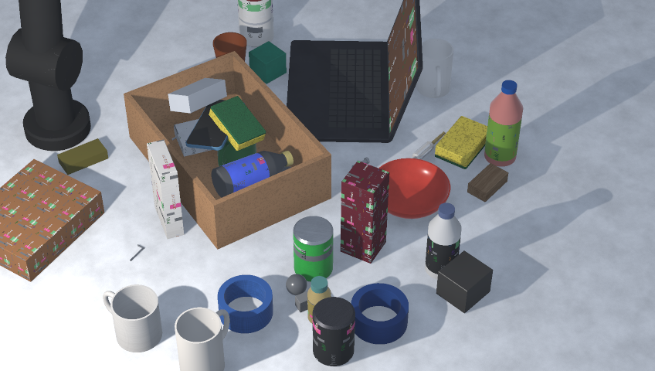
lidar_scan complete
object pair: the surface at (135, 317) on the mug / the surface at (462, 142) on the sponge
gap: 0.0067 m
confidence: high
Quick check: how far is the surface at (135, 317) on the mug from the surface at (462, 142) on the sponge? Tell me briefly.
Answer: That 0.0067 m doesn't fit this picture. I'd estimate 0.77 m.
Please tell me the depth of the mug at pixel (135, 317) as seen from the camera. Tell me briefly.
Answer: Depth: 2.36 m.
